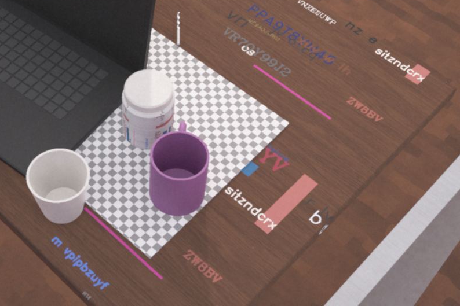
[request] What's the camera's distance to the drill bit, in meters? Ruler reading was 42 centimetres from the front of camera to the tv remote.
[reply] 1.264 m
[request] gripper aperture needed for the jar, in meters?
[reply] 0.07 m
